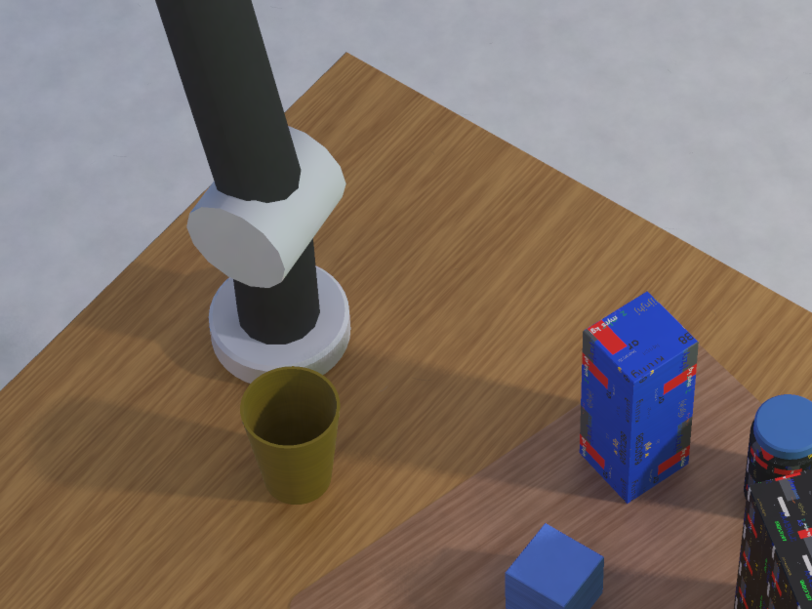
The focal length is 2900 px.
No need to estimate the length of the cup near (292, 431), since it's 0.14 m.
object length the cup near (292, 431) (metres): 0.14
